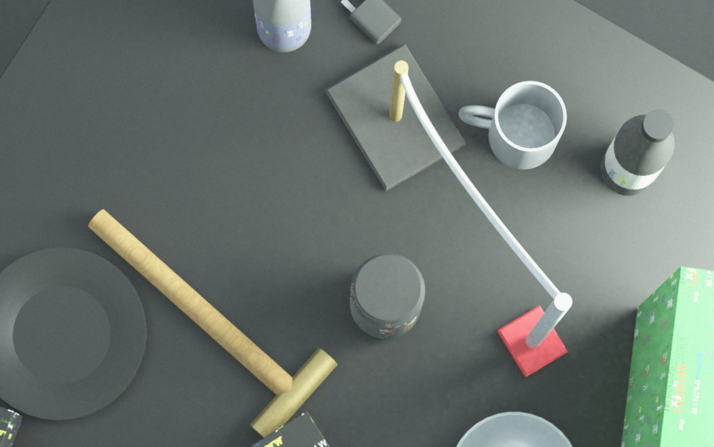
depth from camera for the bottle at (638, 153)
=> 2.22 m.
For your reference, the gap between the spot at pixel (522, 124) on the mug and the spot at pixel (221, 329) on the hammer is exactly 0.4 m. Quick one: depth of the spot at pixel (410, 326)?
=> 2.32 m.
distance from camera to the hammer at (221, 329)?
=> 2.34 m.
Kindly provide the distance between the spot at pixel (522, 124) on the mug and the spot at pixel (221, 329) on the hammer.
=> 0.4 m.
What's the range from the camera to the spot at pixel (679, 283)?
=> 2.07 m.
